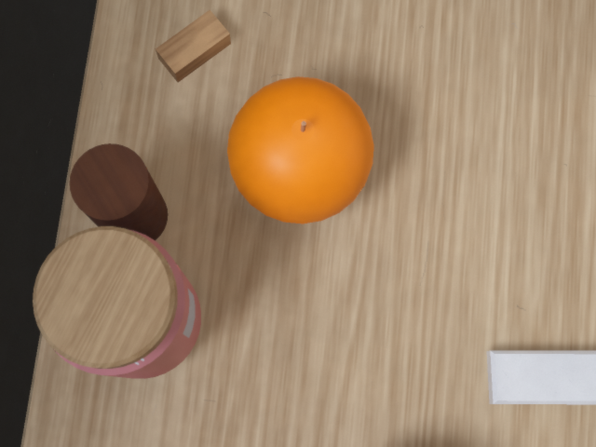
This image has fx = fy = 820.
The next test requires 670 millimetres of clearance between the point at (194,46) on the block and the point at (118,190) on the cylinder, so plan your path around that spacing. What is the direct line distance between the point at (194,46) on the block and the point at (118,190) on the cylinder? 130 millimetres.
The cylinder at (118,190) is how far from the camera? 411 millimetres.
